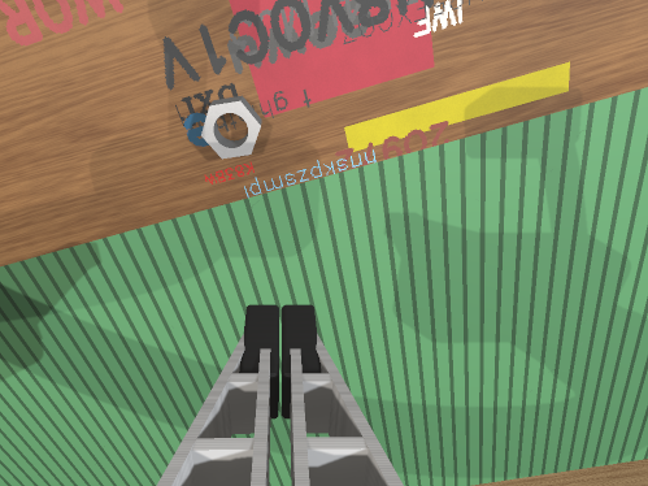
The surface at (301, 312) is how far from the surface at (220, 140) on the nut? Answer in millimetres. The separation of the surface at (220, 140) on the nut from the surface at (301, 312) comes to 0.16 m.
160 millimetres
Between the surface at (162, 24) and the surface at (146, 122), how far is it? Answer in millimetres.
approx. 51 millimetres
